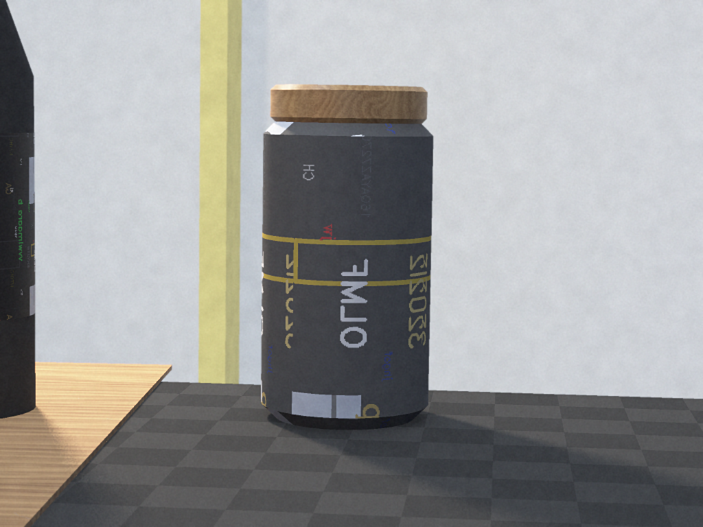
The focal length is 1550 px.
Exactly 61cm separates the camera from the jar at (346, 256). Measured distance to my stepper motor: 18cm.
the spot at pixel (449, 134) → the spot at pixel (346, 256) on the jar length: 319.8cm
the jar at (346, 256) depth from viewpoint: 61cm
